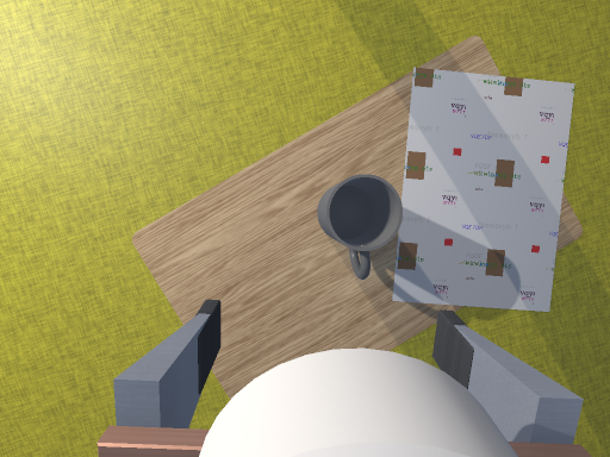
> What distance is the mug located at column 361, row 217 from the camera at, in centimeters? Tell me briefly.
Roughly 45.8 cm.
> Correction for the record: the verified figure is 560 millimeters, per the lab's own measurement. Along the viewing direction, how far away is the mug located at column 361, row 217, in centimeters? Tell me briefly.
From what you told me, 56 cm.
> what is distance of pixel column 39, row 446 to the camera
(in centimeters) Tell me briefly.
The camera is 56.1 cm from pixel column 39, row 446.
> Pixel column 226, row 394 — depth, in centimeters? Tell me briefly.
It's 56.9 cm away.
